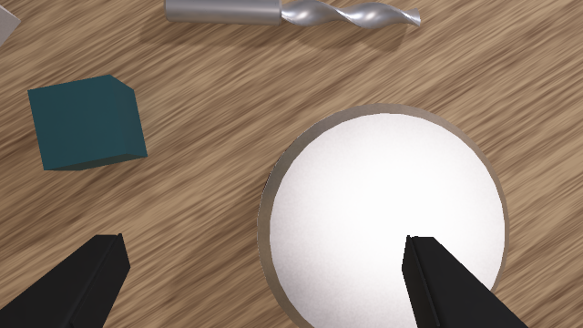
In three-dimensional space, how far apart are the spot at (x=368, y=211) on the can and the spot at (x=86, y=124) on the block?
about 3.8 inches
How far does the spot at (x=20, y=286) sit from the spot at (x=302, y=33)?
about 5.8 inches
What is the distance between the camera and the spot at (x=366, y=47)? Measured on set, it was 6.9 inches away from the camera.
6.9 inches
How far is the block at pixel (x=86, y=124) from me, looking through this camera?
about 5.6 inches
